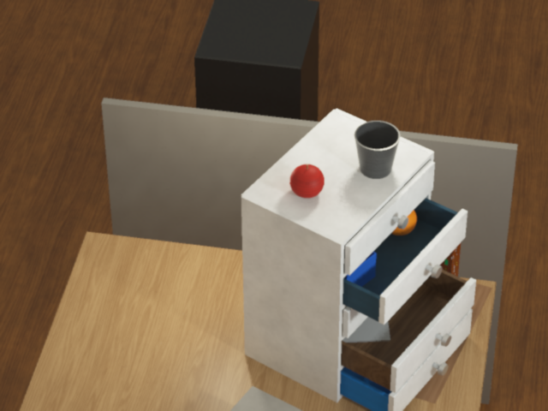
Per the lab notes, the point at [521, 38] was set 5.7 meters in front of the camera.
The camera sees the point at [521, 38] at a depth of 5.7 meters.
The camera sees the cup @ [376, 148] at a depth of 3.61 meters.
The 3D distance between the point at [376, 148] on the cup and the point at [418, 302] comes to 0.38 meters.
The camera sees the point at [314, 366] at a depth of 3.72 meters.
